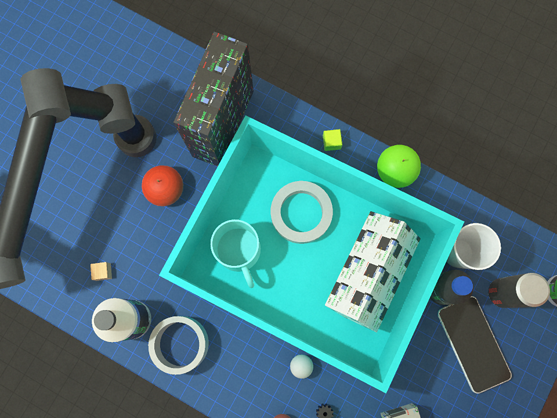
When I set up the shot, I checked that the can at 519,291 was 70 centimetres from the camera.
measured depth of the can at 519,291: 70 centimetres
